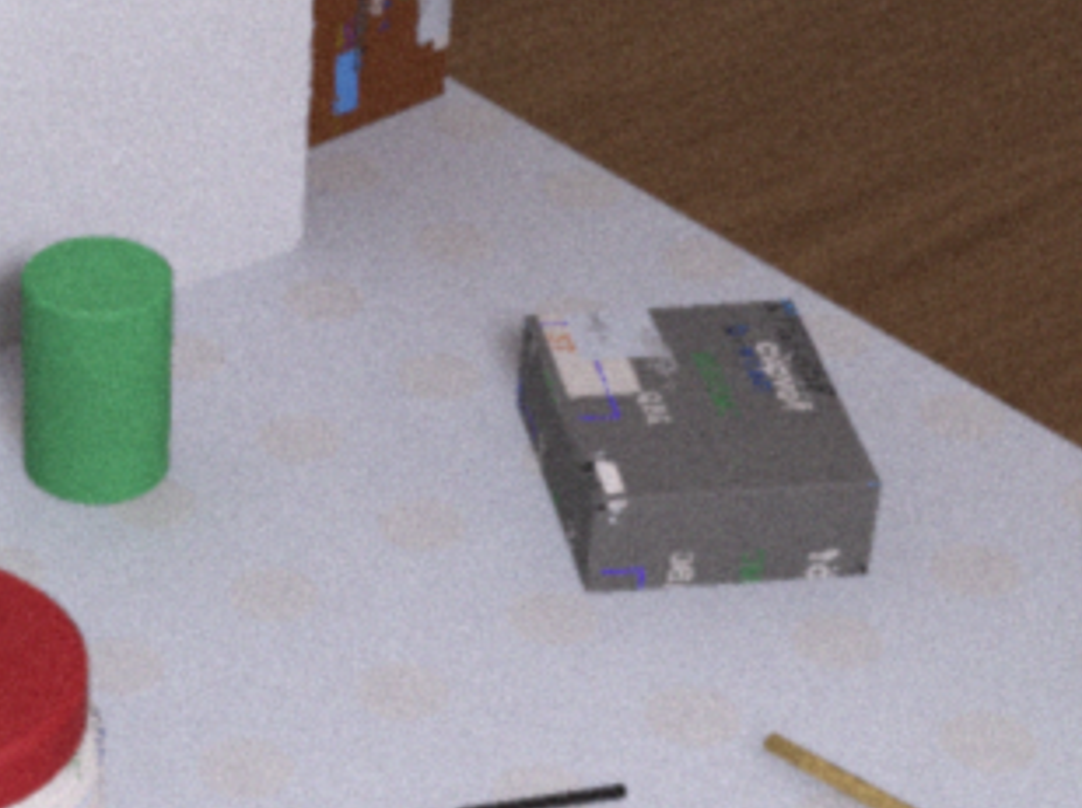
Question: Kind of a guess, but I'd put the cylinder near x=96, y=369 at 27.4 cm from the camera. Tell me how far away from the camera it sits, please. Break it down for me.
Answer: True size ≈ 6.7 cm
Edges: (98, 236), (98, 501)
Size in the image = 501 - 236 = 265 px
Focal length ≈ 3770 px
Depth = focal length · true size / size in the image = 3770 · 6.7 / 265 = 95.3 cm
